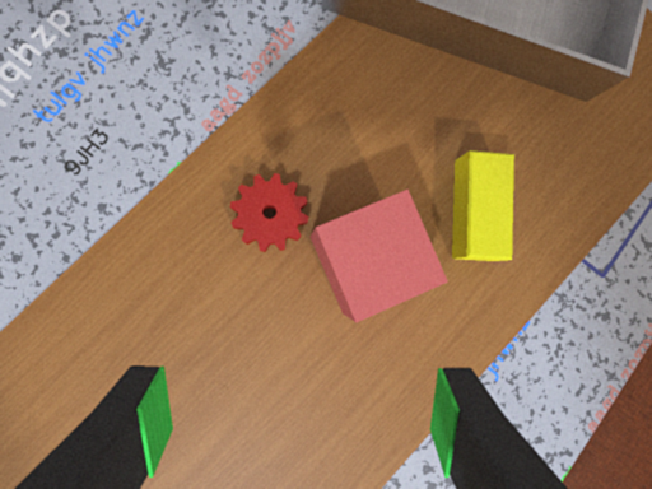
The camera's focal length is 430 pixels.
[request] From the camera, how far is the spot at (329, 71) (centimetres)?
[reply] 27.9 cm.
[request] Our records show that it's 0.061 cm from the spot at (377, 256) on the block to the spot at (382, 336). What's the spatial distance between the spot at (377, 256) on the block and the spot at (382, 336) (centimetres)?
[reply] About 7.2 cm, going by the photo. Is 0.061 cm a typo?
